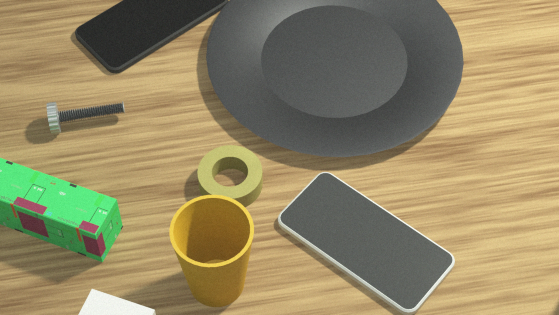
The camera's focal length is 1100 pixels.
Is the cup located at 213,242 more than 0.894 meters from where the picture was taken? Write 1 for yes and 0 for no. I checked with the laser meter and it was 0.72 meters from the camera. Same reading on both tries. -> 0
